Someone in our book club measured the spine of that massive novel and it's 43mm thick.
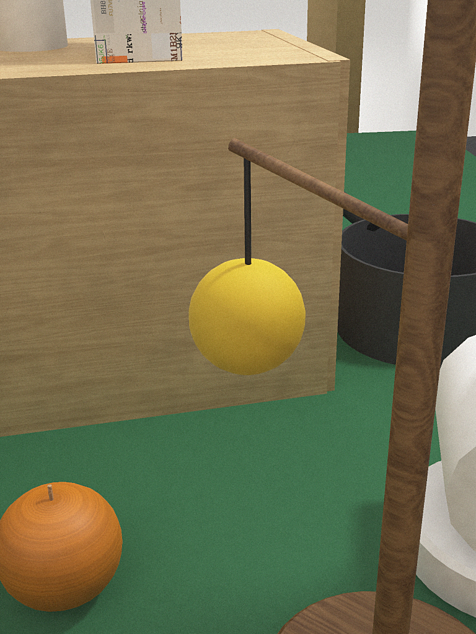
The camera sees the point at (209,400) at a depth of 673mm.
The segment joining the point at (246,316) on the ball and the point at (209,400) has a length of 331mm.
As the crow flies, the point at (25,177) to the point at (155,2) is 157mm.
